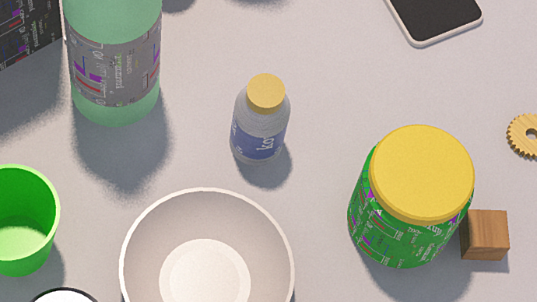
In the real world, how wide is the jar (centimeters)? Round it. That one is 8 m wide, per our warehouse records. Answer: It looks closer to 8 centimetres, so I'd double-check that 8 m.
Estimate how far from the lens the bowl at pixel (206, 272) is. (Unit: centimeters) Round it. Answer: 105 centimetres
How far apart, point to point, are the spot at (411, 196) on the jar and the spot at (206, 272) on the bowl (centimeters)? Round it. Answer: 18 centimetres
